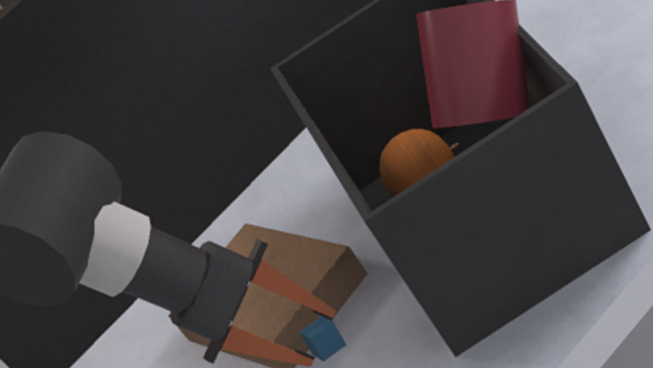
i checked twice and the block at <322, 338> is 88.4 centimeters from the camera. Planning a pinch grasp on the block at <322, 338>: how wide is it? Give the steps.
Distance from the camera = 88.4 cm (from the question)
Opposite edges: (309, 347), (336, 329)
Apparent size = √((336 - 309)² + (347 - 329)²) = 32 px
Focal length ≈ 1460 px
Actual size = distance from the camera · apparent size / focal length = 88.4 · 32 / 1460 = 1.9 cm
